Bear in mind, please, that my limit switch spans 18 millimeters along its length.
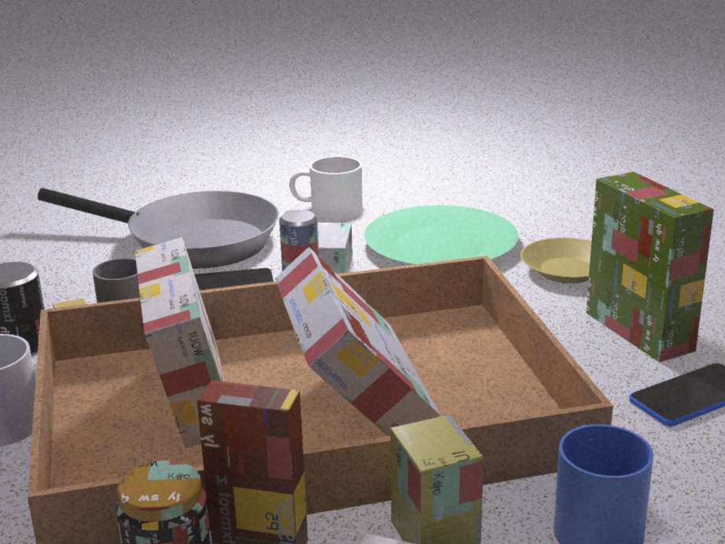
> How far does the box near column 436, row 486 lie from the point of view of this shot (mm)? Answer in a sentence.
The camera is separated from the box near column 436, row 486 by 988 millimeters.
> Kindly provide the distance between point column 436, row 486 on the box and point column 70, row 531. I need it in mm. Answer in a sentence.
The straight-line distance between point column 436, row 486 on the box and point column 70, row 531 is 360 millimeters.
